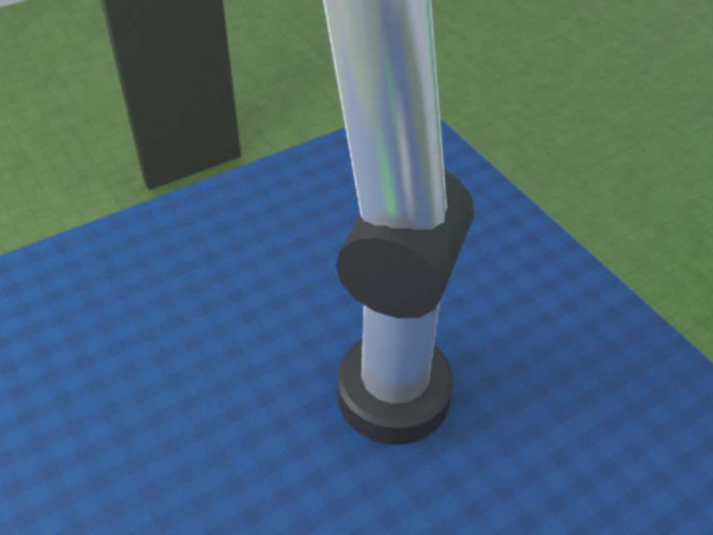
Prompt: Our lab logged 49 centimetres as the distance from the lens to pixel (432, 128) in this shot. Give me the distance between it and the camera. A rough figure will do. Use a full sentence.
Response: The z-distance from the camera to pixel (432, 128) is 49 centimetres.

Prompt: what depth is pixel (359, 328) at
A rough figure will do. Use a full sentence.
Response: The camera sees pixel (359, 328) at a depth of 78 centimetres.

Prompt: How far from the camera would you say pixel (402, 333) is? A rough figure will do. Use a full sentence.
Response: The distance between the lens and pixel (402, 333) is 61 centimetres.

